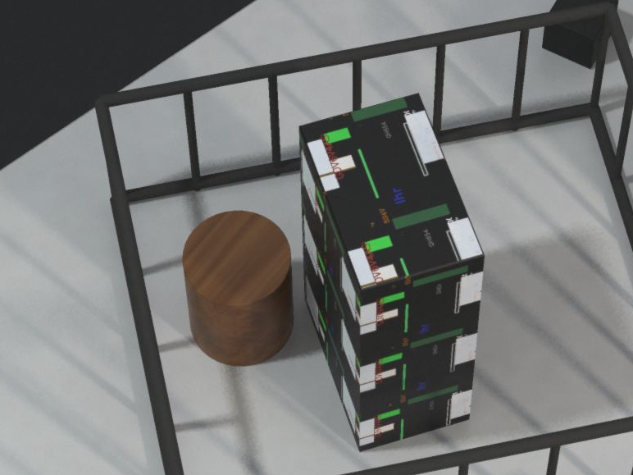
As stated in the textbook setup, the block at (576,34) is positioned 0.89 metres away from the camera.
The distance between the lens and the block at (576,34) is 0.89 metres.
